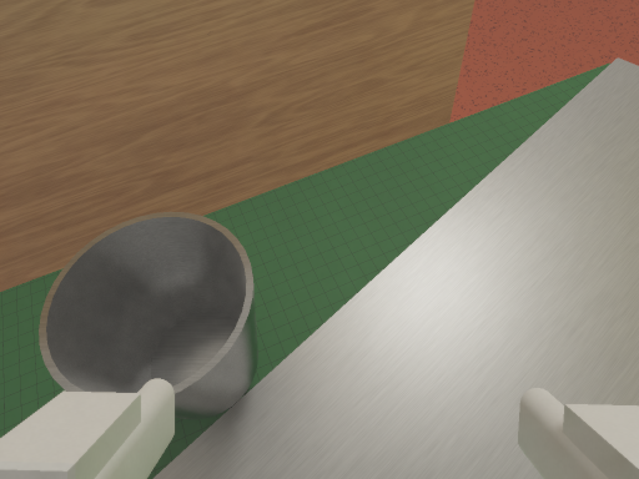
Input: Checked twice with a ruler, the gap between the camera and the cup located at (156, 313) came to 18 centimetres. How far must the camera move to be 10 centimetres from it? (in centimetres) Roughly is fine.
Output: 8 centimetres
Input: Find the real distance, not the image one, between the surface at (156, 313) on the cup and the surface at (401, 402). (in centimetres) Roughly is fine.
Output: 10 centimetres
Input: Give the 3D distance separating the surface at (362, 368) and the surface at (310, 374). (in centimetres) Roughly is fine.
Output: 2 centimetres
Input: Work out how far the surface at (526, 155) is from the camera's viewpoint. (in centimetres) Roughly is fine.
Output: 23 centimetres
